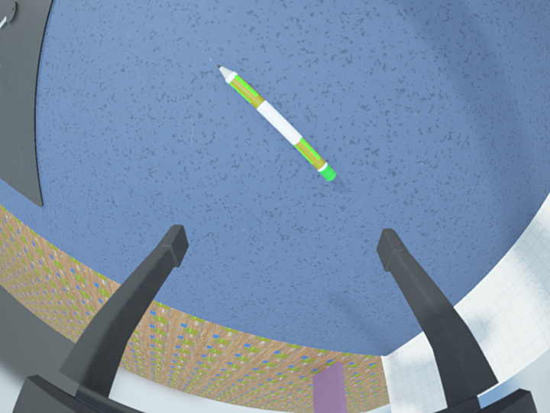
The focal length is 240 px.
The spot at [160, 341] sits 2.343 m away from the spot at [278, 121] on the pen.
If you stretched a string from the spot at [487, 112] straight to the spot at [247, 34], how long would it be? Straight line: 0.194 m.
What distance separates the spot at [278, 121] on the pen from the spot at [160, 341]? I get 2.343 m.
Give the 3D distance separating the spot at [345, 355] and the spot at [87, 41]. It comes to 2.239 m.
